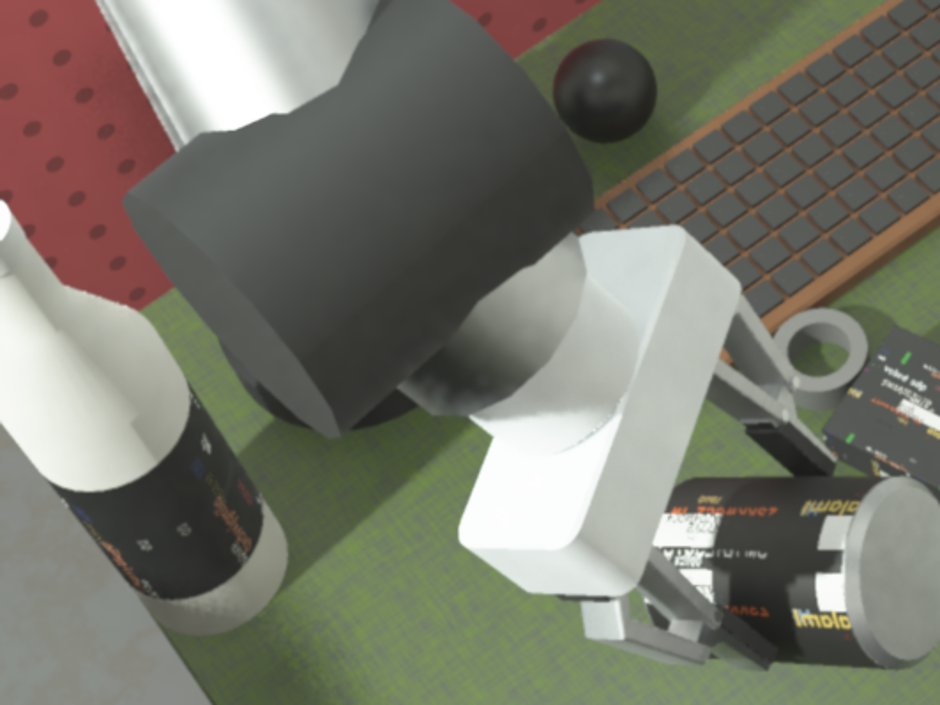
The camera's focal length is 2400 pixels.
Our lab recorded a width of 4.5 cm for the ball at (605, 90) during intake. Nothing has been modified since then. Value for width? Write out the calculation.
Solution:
Actual size ≈ 4.5 cm (given)
There's nothing to calculate: the width is 4.5 cm.
